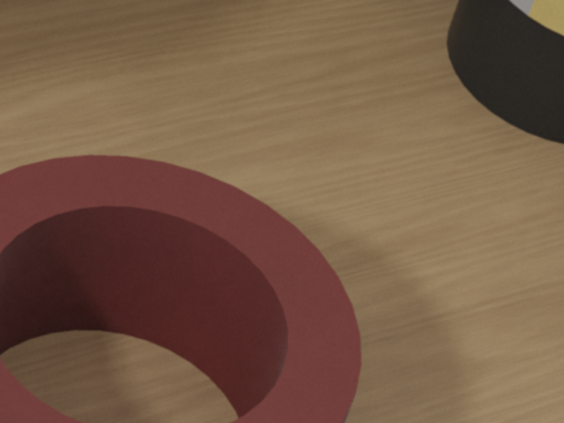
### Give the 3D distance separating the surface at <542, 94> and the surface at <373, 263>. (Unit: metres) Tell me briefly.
About 0.086 metres.

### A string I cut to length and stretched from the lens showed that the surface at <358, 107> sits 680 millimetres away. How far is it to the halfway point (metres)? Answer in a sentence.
Going by the figure you gave, it's 0.34 metres.

